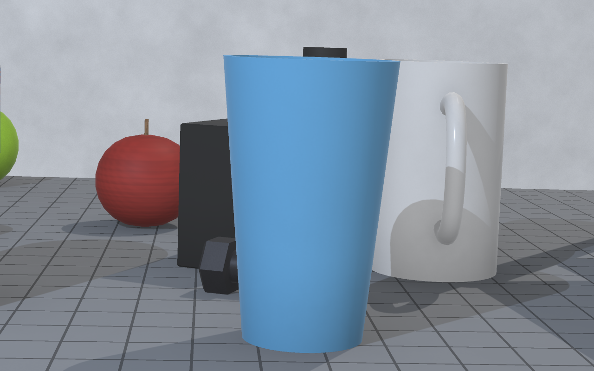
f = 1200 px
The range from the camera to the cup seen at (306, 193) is 457 millimeters.
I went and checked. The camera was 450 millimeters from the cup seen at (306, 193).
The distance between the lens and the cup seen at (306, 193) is 450 millimeters.
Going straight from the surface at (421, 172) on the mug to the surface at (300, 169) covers 168 millimeters.
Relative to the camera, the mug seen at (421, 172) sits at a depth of 605 millimeters.
